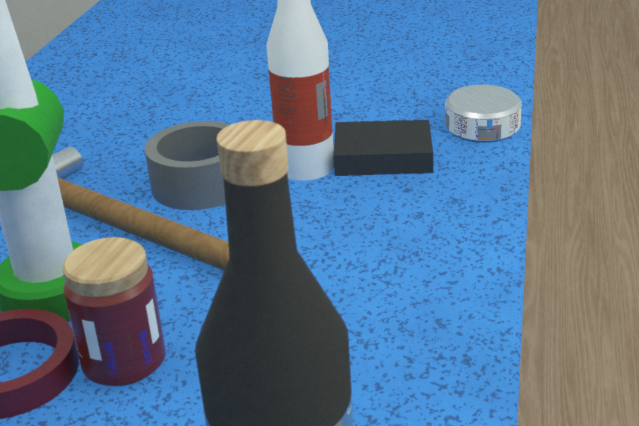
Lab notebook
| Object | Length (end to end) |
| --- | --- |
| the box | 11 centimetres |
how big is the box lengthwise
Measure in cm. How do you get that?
Actual size = 11.0 cm (as stated)
So the length is 11.0 cm.
